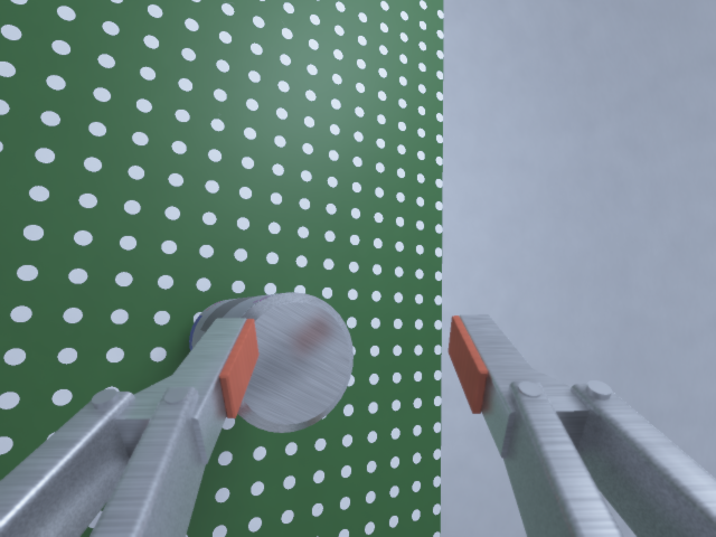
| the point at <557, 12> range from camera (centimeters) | 213.2 |
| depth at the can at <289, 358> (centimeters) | 13.9 |
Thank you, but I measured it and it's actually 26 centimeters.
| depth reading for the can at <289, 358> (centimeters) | 26 |
